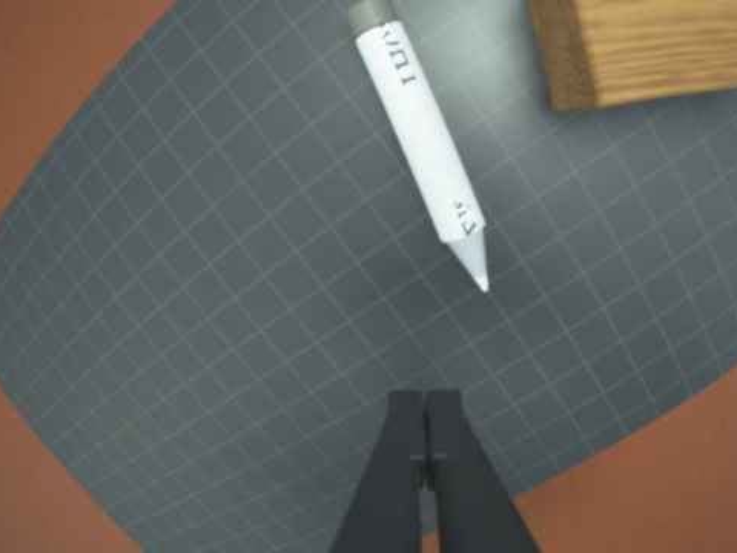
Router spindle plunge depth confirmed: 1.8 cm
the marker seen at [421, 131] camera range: 14.6 cm
